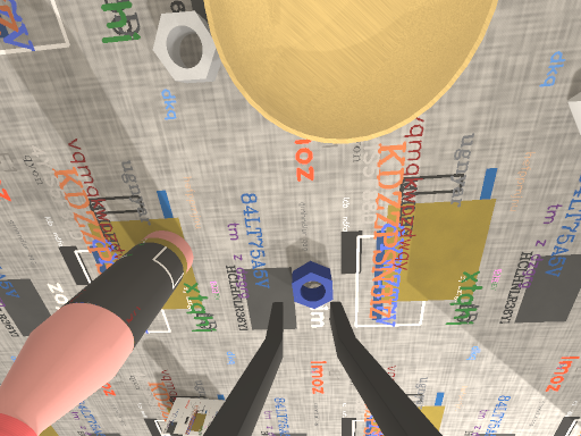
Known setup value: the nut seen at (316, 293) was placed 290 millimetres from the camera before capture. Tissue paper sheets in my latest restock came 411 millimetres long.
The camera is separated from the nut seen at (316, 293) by 290 millimetres.
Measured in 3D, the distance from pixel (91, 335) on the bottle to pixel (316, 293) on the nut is 201 millimetres.
